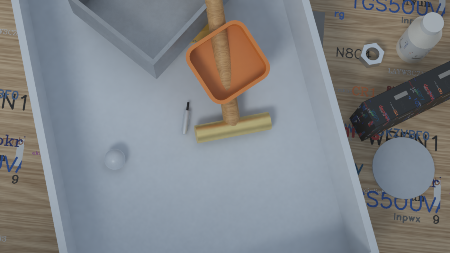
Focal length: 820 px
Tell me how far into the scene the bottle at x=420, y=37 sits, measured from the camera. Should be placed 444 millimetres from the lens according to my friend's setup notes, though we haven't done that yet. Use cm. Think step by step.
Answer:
Real size ≈ 4.6 cm
Endpoints: (409, 26), (432, 47)
Size in the image = √((432 − 409)² + (47 − 26)²) = 31 px
Distance = focal length × real size ÷ size in the image = 820 × 4.6 ÷ 31 = 121.7 cm
